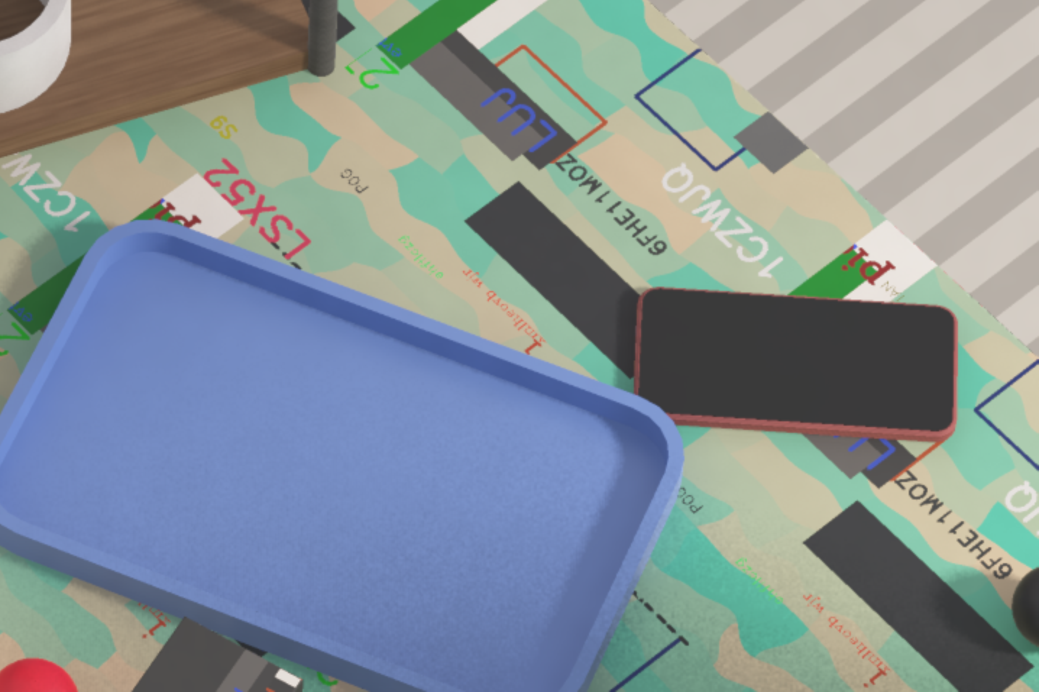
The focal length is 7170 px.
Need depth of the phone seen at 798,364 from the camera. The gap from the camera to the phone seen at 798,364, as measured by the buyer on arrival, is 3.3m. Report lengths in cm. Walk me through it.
Distance from the camera = 330.0 cm (from the question)
Answer: 330.0 cm
